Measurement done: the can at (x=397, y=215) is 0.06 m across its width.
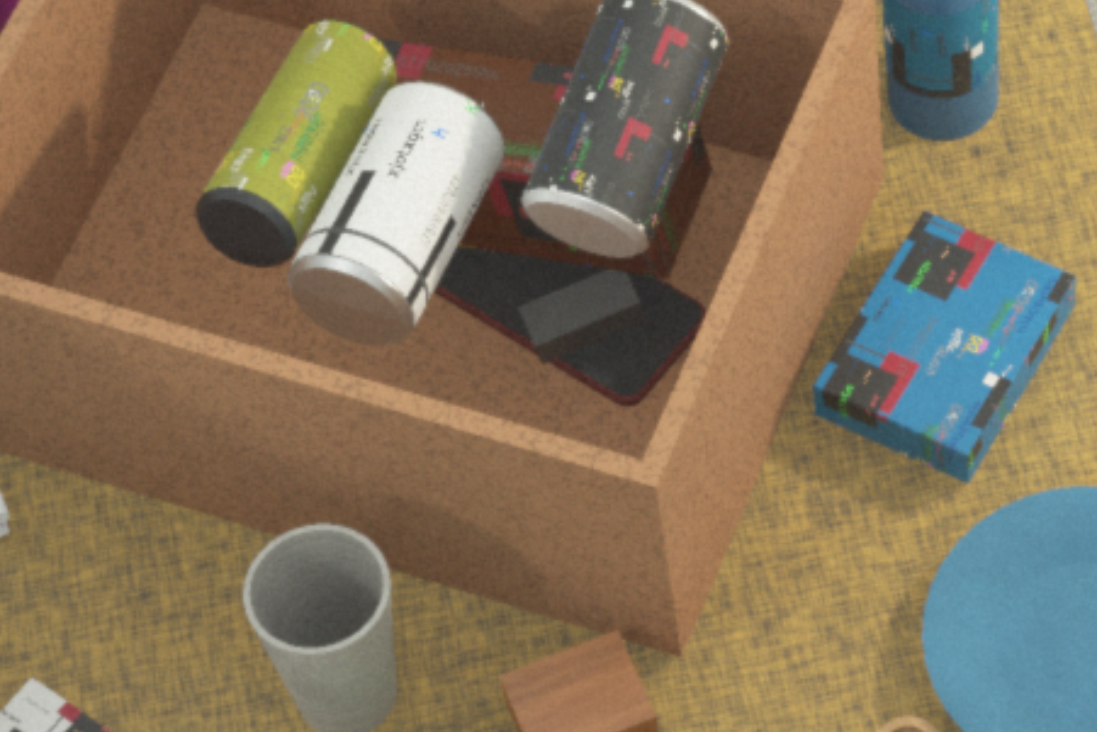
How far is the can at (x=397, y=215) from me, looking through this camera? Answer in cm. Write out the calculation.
Actual span = 6.0 cm (from the question)
Edges: (337, 182), (456, 244)
Apparent span = √((456 - 337)² + (244 - 182)²) = 134 px
Focal length ≈ 4340 px
Distance from the camera = focal length · actual span / apparent span = 4340 · 6.0 / 134 = 194.3 cm
